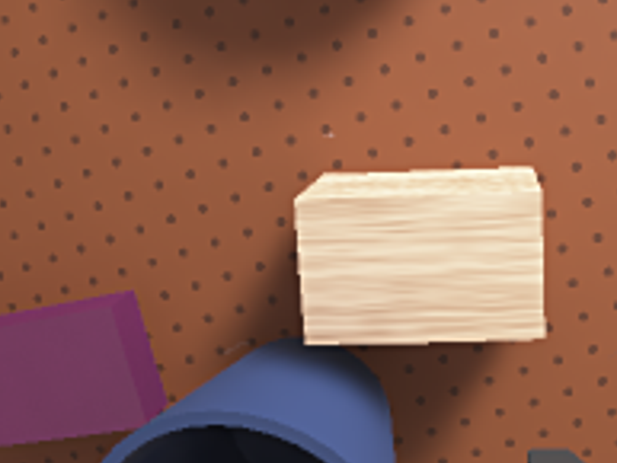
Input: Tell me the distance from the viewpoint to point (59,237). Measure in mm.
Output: Approx. 262 mm.
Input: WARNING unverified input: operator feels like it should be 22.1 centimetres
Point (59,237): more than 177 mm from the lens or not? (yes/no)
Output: Yes.
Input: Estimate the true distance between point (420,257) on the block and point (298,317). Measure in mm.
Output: Approx. 59 mm.
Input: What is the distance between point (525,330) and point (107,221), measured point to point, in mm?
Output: Approx. 121 mm.
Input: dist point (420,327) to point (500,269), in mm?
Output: Approx. 22 mm.
